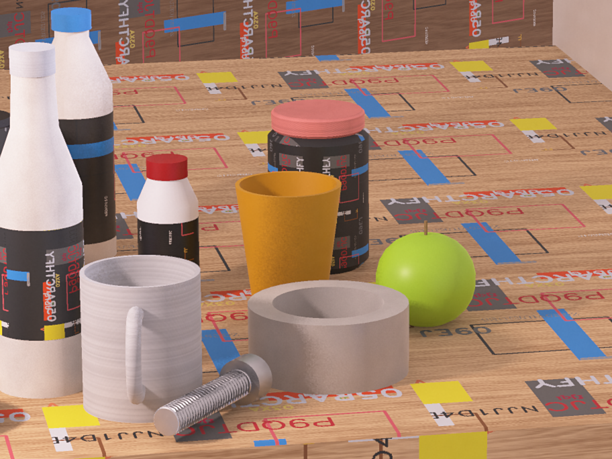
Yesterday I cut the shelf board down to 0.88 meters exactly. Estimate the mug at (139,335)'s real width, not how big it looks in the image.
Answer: Somewhere near 0.08 meters.
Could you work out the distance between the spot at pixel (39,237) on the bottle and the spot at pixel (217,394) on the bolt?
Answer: 0.16 meters or so.
